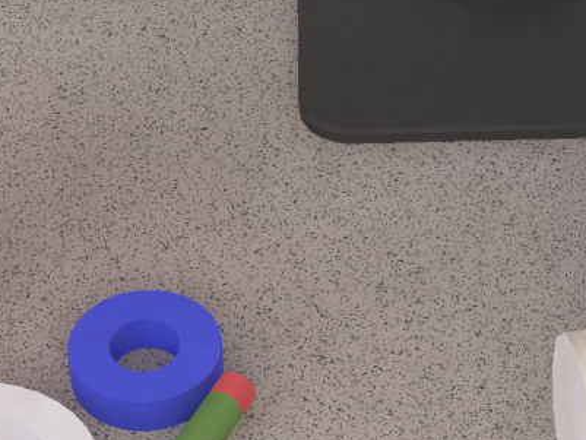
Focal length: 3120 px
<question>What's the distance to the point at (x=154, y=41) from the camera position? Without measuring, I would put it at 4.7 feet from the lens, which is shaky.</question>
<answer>5.2 feet</answer>
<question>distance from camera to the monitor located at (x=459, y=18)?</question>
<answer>5.1 feet</answer>
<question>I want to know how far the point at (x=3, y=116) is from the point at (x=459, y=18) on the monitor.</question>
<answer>0.8 feet</answer>
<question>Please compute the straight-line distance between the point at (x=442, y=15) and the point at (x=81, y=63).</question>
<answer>0.6 feet</answer>
